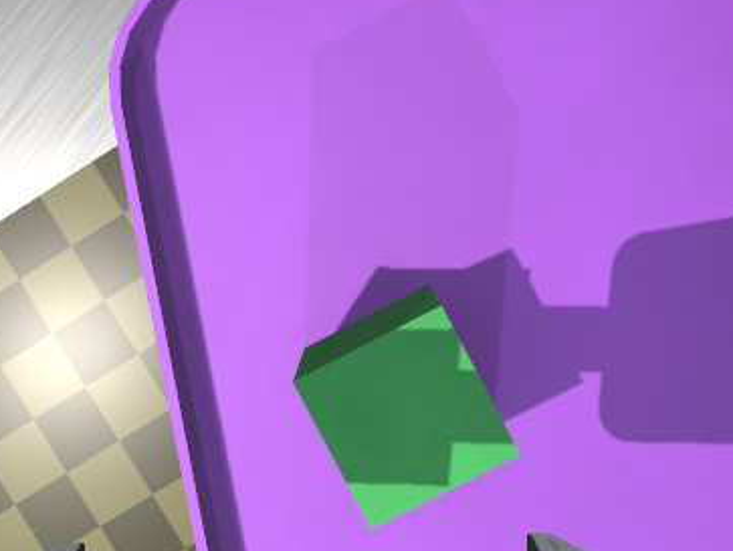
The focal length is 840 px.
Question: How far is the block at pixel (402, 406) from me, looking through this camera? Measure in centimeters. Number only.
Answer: 19.5

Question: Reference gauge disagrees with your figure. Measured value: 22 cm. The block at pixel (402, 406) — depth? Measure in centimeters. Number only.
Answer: 22

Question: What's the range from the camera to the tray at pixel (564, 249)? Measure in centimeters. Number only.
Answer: 25.9

